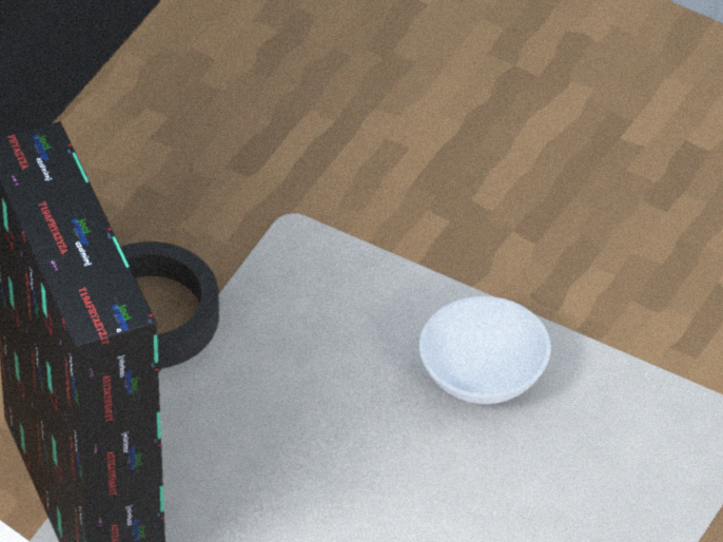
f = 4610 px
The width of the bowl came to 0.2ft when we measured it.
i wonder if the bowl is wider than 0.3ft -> No
